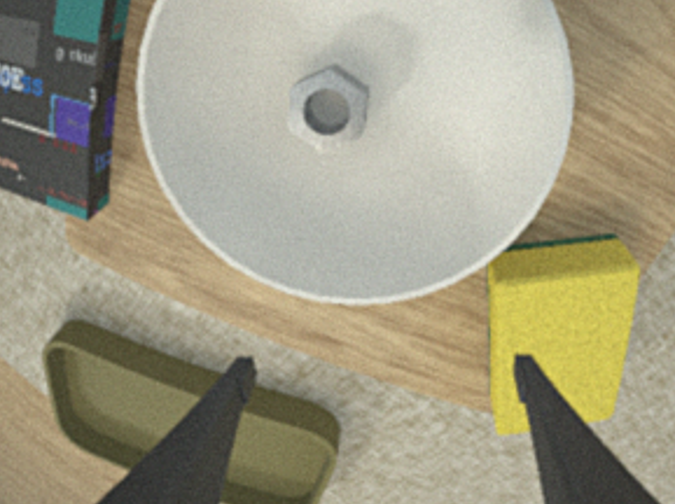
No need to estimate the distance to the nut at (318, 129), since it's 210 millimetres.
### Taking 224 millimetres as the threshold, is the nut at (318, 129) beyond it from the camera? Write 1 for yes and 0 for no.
0

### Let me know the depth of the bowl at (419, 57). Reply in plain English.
199 millimetres from the camera.

